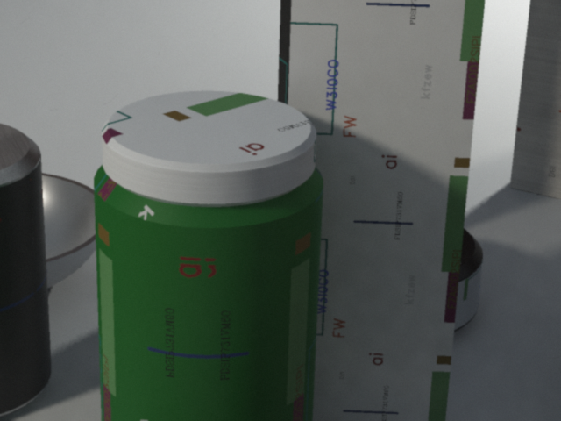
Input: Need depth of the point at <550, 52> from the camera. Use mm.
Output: Around 749 mm.
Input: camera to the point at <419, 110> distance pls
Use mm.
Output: Around 493 mm.
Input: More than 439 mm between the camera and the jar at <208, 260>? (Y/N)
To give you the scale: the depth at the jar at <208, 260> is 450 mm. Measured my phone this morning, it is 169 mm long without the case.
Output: Y.
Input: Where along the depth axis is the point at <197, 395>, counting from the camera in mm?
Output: Around 472 mm.
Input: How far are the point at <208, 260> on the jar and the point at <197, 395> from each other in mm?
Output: Around 53 mm.
